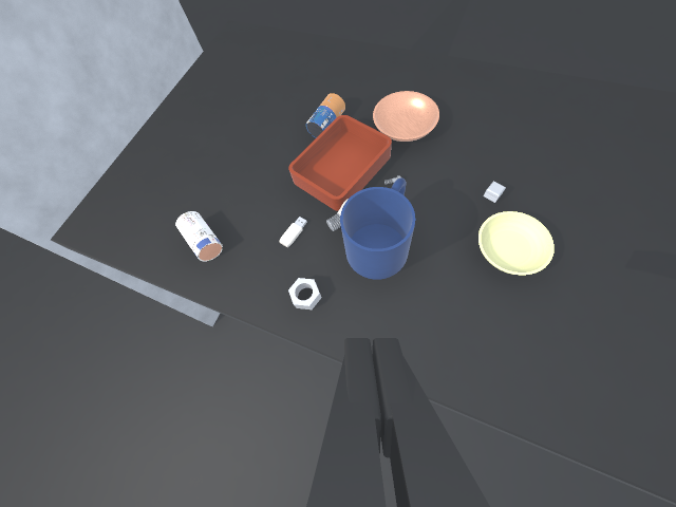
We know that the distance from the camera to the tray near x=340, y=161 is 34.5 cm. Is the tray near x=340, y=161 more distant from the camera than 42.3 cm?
No
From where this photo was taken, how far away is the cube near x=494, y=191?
30 cm
